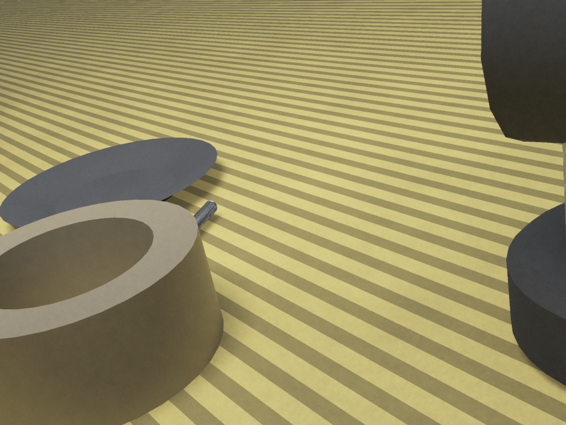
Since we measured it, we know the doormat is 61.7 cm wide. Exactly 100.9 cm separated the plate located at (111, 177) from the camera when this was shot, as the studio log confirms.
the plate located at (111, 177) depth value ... 100.9 cm.
